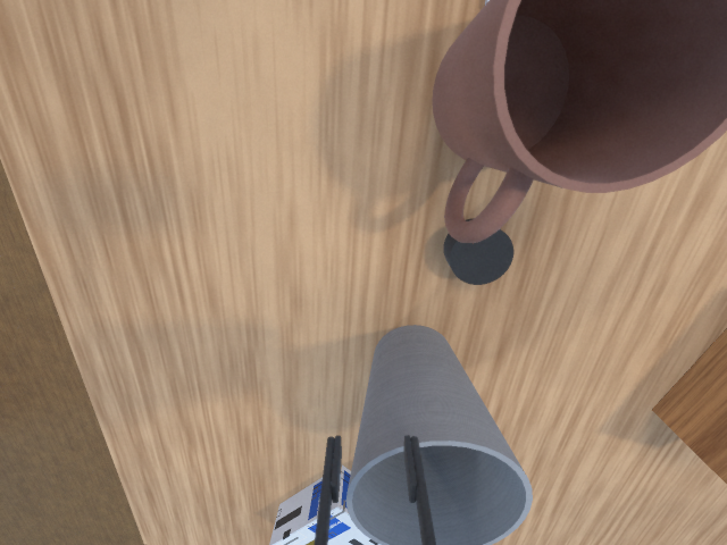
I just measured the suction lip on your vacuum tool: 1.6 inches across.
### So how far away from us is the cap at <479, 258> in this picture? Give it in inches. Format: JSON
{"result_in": 7.8}

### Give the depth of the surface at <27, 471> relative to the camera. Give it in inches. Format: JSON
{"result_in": 72.3}

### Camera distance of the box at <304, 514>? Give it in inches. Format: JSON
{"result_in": 11.7}

